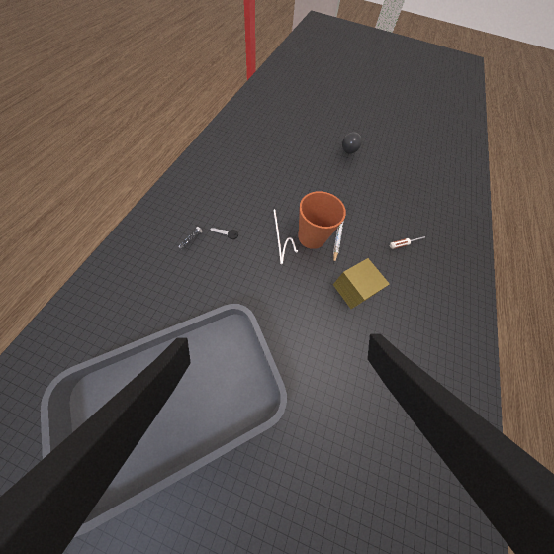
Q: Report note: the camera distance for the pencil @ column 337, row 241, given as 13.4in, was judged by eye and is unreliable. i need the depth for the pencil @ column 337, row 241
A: ~15.8in
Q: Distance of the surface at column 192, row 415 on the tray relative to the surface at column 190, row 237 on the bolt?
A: ~10.7in
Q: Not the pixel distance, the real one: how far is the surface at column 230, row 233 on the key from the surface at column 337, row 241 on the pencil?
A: ~7.9in
